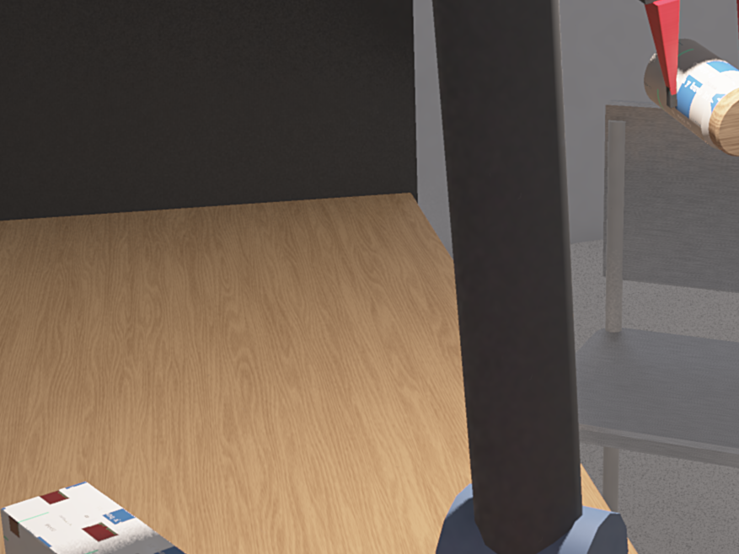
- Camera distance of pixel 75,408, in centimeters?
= 166.2
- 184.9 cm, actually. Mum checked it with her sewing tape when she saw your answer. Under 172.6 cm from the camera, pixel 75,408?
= No.
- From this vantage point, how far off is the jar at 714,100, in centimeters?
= 142.8
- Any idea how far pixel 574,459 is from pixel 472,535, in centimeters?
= 10.6
